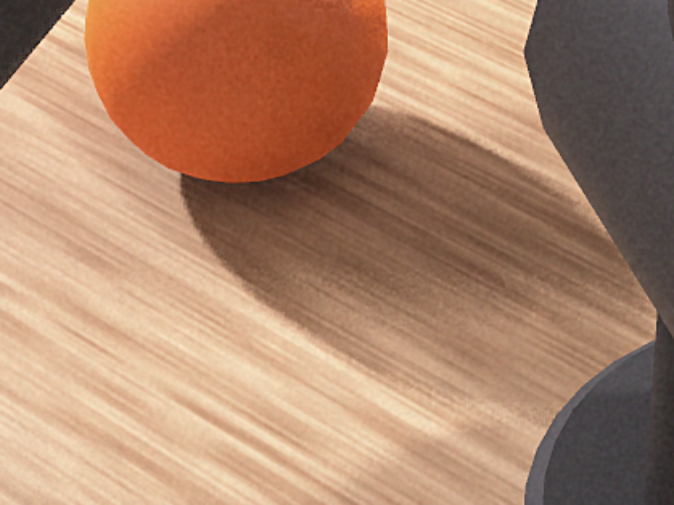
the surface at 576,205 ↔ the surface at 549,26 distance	18 cm
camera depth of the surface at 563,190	61 cm
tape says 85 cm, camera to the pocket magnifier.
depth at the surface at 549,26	43 cm
